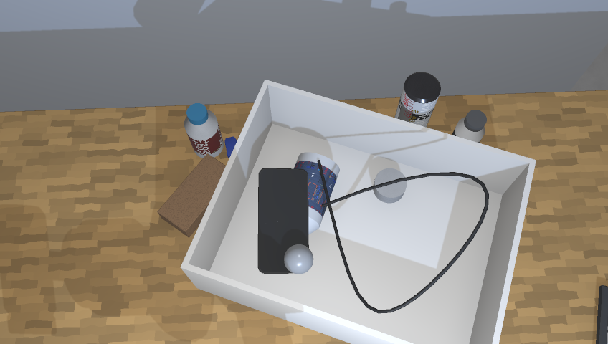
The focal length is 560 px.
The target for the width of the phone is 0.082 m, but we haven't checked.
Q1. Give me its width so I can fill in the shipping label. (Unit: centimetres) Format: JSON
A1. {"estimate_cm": 6.9}

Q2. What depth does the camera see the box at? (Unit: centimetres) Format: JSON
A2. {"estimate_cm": 84.9}

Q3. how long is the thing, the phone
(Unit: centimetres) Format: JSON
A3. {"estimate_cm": 14.5}

